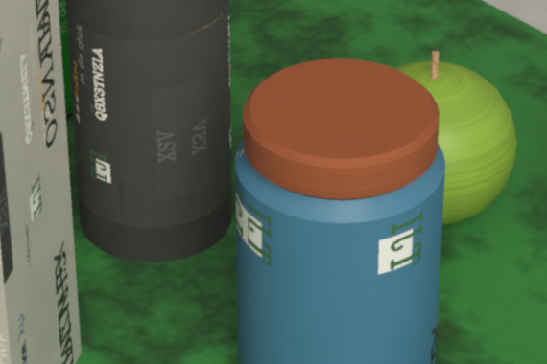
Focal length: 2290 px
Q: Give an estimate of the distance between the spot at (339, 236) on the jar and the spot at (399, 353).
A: 5.4 cm.
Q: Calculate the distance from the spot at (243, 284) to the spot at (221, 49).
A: 9.1 cm.
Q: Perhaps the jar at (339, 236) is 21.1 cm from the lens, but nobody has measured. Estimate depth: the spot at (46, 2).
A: 66.7 cm.
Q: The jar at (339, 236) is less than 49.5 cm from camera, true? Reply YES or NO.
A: NO.
